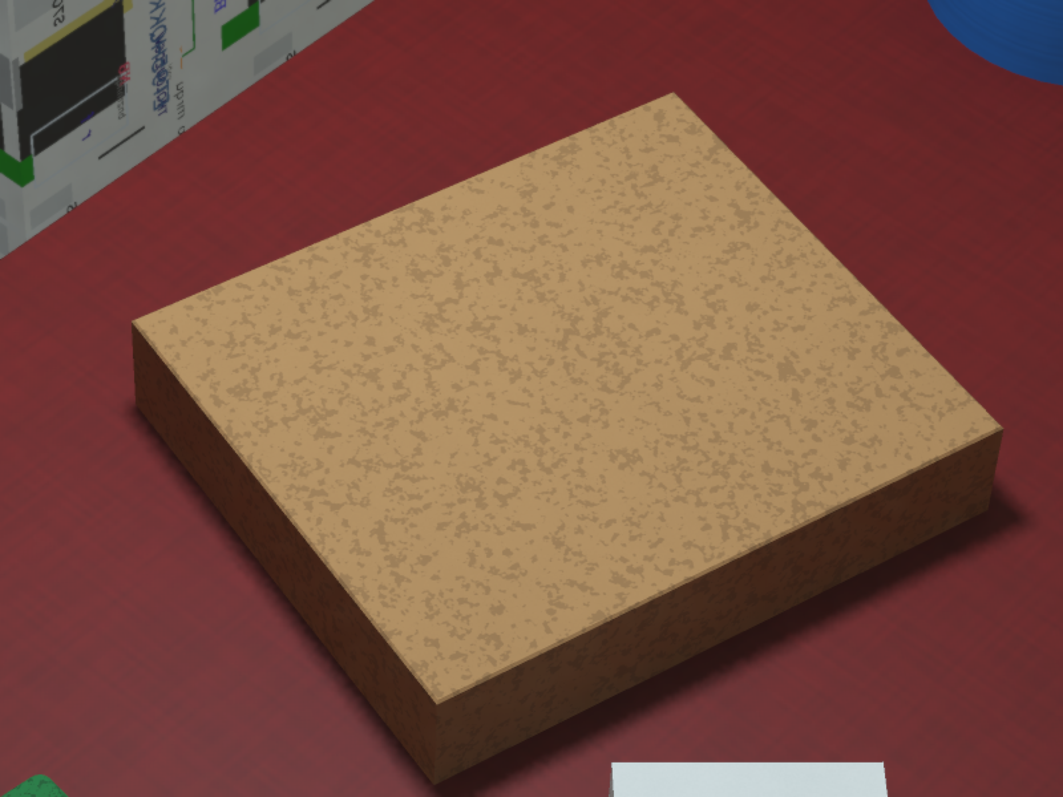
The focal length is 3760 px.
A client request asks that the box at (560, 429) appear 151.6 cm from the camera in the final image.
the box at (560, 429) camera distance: 110 cm
